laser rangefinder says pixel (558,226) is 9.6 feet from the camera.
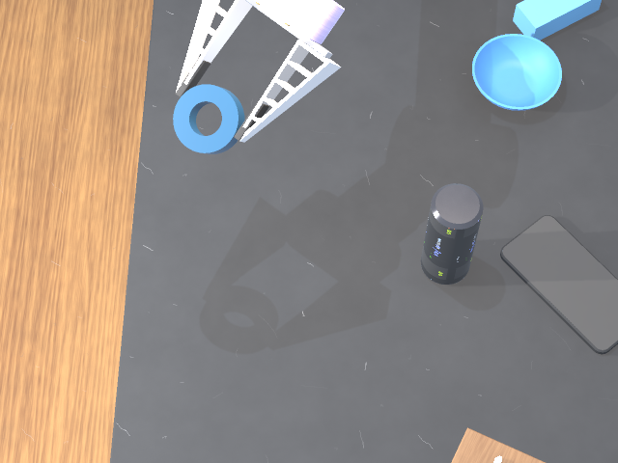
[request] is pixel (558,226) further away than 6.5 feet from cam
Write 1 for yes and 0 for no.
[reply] 1
